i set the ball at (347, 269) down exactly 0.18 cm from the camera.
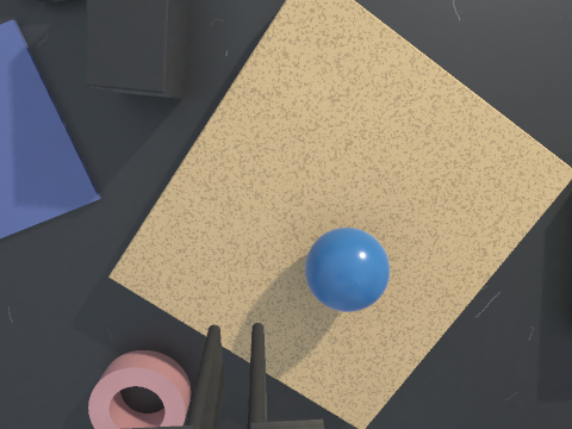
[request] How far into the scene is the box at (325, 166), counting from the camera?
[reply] 0.214m
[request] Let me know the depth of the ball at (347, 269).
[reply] Roughly 0.185m. The 0.18 cm figure must have the wrong number or unit.
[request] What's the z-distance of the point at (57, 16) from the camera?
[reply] 0.216m
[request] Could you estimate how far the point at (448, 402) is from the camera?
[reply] 0.274m
